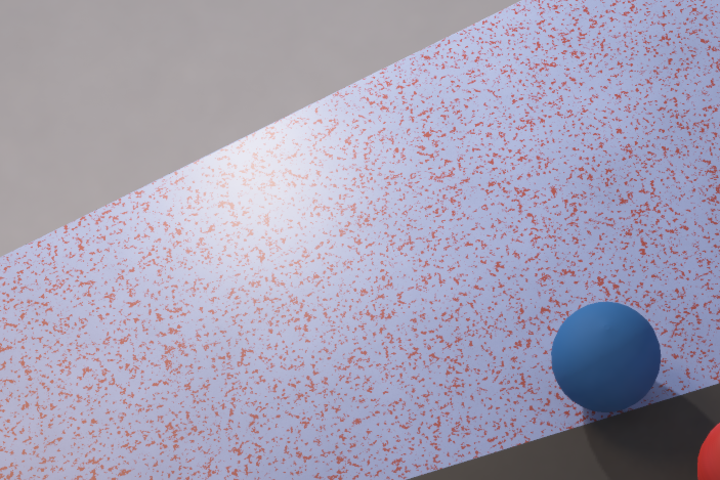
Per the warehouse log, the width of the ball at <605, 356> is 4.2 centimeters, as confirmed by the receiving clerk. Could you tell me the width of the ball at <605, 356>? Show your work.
True span ~ 4.2 cm (your figure)
Answer: 4.2 cm
